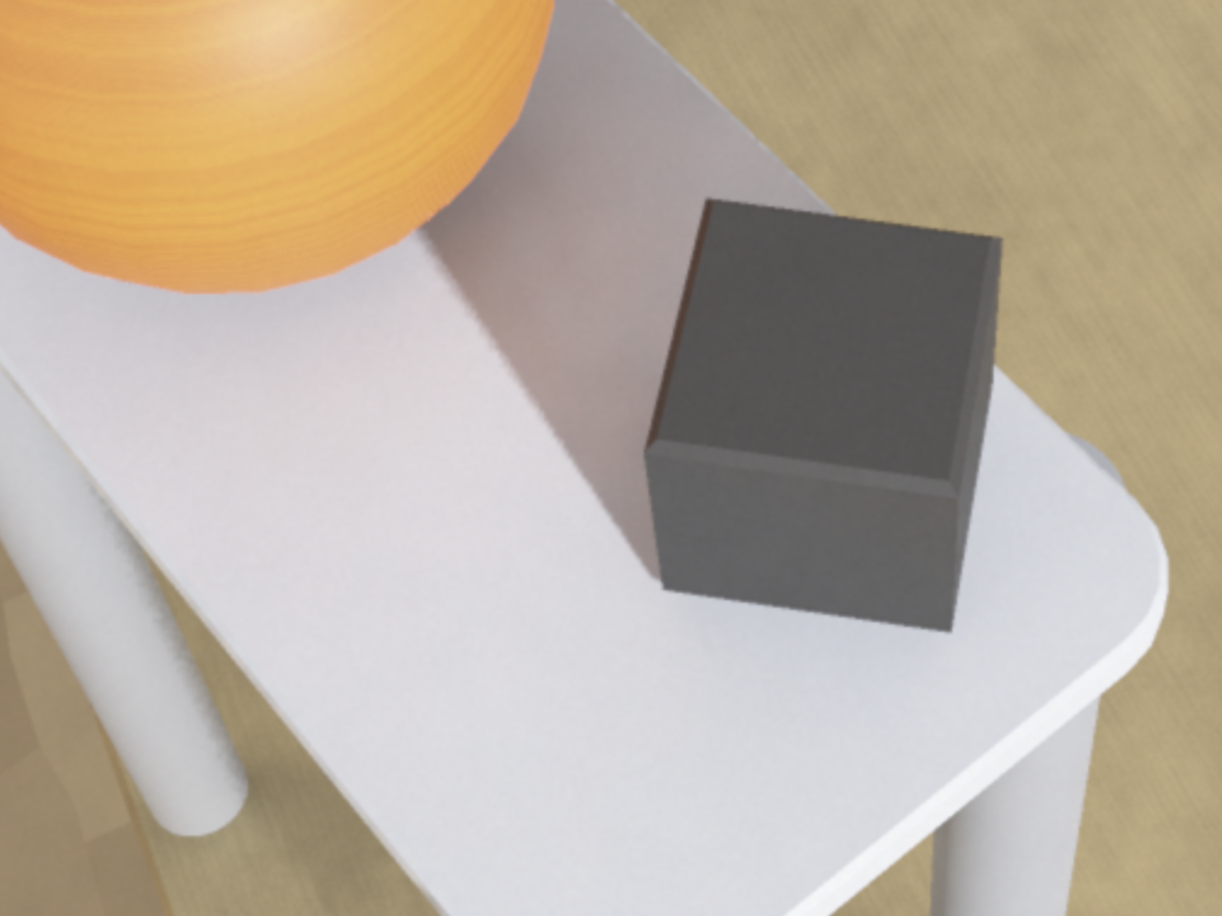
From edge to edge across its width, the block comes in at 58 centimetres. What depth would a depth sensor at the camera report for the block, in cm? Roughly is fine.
31 centimetres

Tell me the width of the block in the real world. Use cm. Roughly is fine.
58 centimetres can't be right. It looks like about 4 centimetres.

